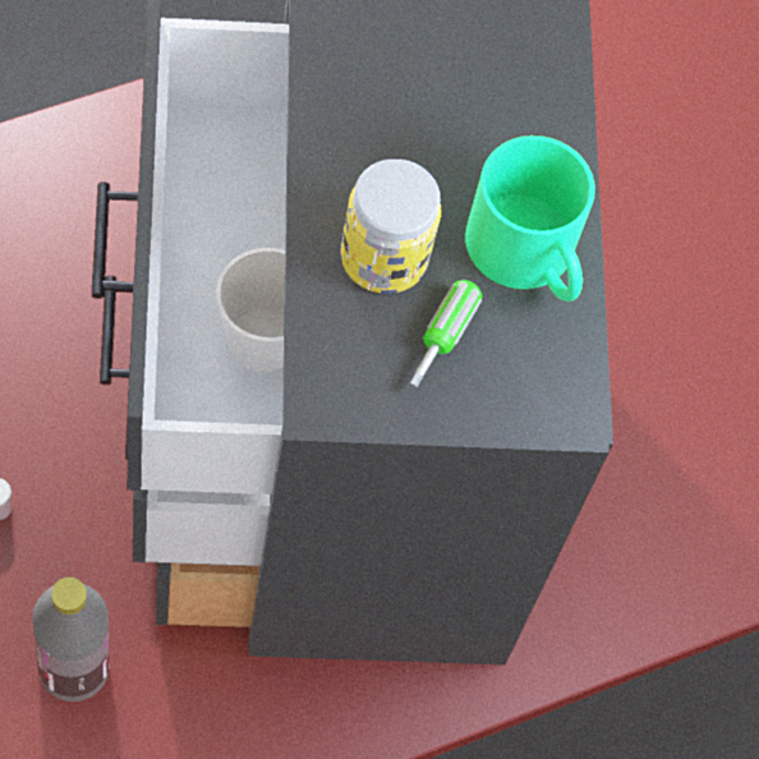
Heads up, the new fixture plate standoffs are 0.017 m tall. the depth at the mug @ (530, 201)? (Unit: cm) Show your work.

True span ≈ 11.9 cm
Edges: (516, 288), (553, 139)
Apparent span = √((553 − 516)² + (288 − 139)²) = 154 px
Focal length ≈ 2260 px
Depth = focal length × true span ÷ apparent span = 2260 × 11.9 ÷ 154 = 174.6 cm
